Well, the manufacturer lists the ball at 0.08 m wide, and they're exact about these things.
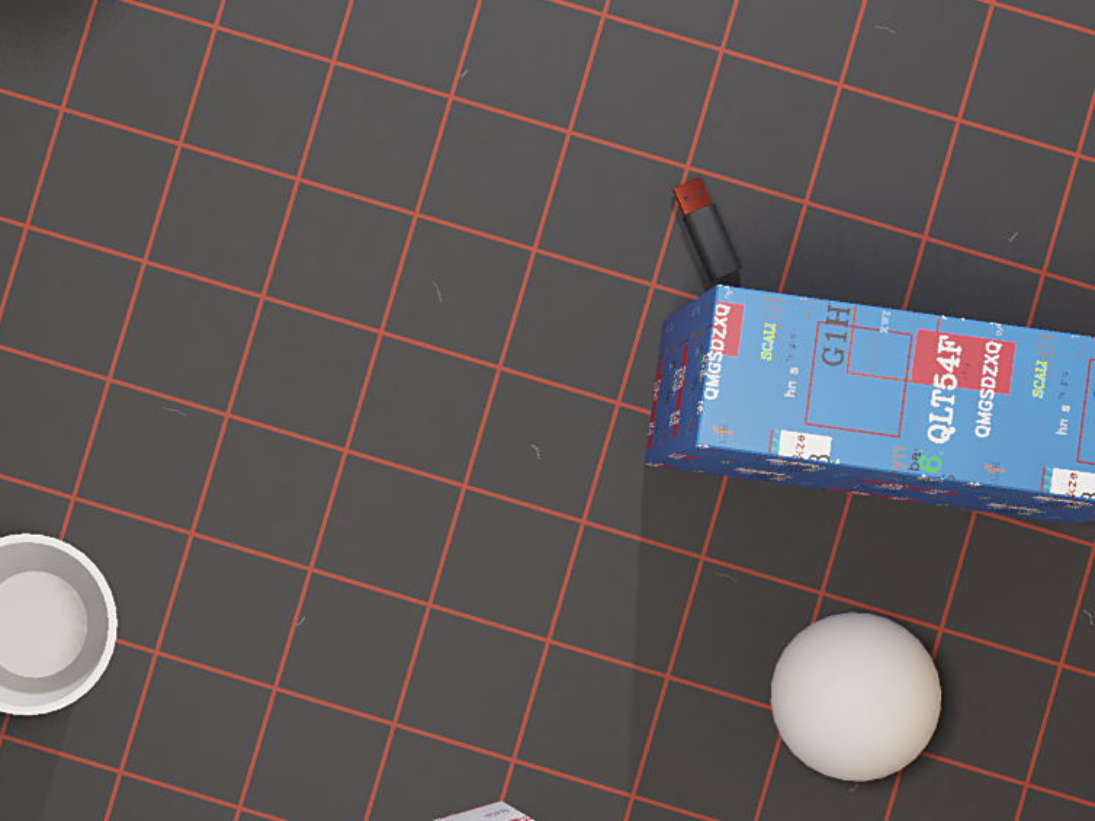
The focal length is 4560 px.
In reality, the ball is 0.08 m wide.
